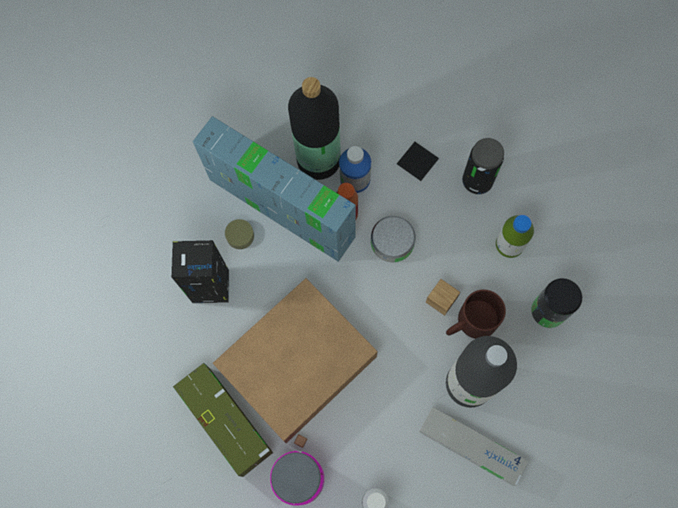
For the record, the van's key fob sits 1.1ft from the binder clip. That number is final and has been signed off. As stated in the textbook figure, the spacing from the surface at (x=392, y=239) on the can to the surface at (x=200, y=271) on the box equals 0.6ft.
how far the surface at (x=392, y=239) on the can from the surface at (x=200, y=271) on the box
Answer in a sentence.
The Euclidean distance from the surface at (x=392, y=239) on the can to the surface at (x=200, y=271) on the box measures 0.6ft.
